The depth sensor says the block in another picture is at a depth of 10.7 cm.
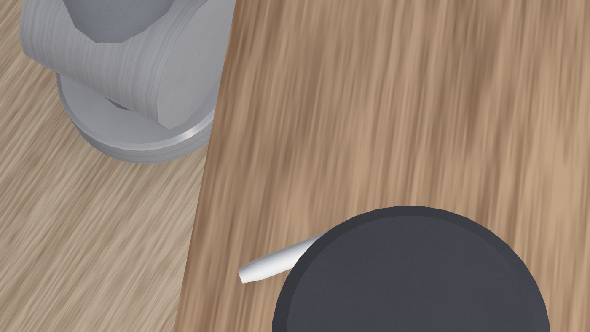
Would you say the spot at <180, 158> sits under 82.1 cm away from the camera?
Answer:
no
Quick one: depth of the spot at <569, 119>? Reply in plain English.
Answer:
The range from the camera to the spot at <569, 119> is 43.9 cm.
